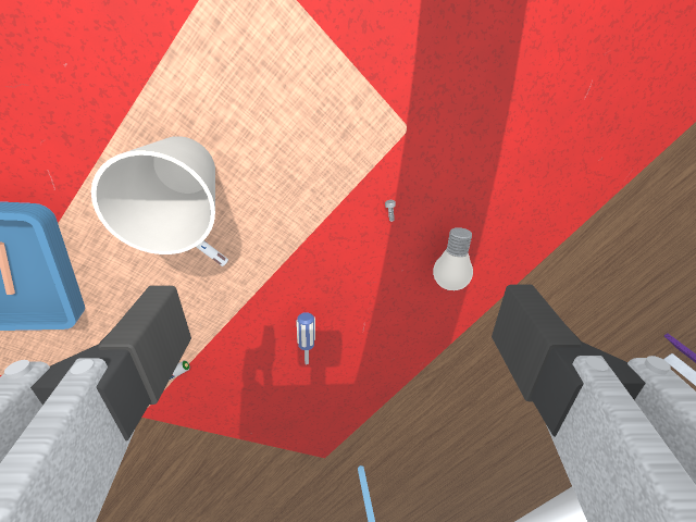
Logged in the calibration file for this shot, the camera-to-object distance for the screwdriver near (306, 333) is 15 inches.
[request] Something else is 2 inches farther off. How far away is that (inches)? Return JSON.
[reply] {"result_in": 17}
